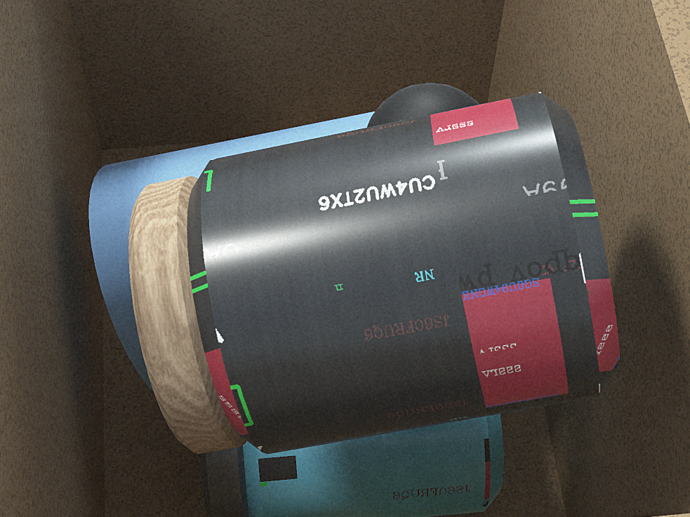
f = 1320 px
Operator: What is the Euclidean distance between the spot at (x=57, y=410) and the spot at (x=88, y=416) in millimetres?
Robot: 73 mm.
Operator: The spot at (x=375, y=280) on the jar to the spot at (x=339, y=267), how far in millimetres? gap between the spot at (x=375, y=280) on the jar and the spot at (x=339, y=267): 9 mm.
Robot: 9 mm.
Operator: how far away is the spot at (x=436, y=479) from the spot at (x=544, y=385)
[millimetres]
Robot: 154 mm.
